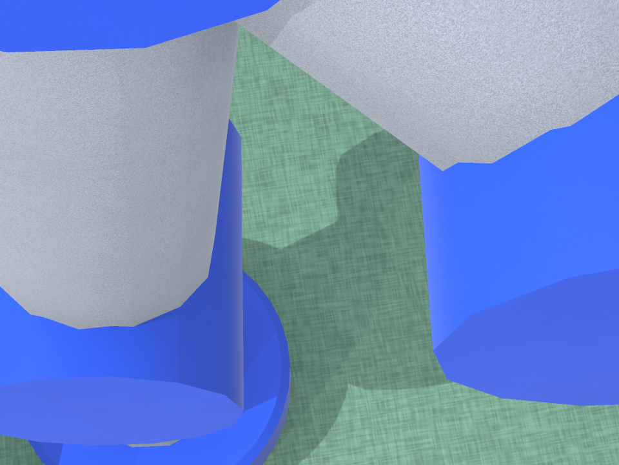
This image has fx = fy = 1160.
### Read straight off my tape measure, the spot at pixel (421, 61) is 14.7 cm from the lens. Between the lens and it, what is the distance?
No need to estimate: it's 14.7 cm.

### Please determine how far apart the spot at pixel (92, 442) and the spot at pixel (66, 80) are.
19.4 cm

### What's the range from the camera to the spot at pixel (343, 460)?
The depth is 43.9 cm.

